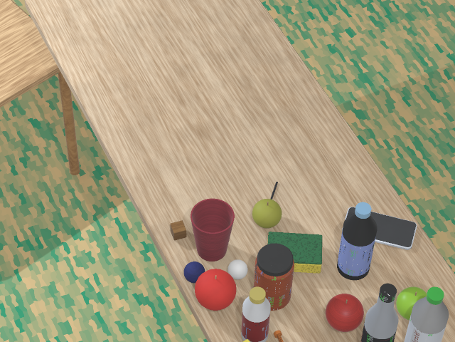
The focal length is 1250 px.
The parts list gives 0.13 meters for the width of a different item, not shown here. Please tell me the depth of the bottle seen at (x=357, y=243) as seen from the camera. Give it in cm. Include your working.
True span ≈ 6.3 cm
Opposite edges: (341, 238), (374, 243)
Span in pixels = √((374 − 341)² + (243 − 238)²) = 33 px
Distance = focal length × true span / span in pixels = 1250 × 6.3 / 33 = 238.6 cm
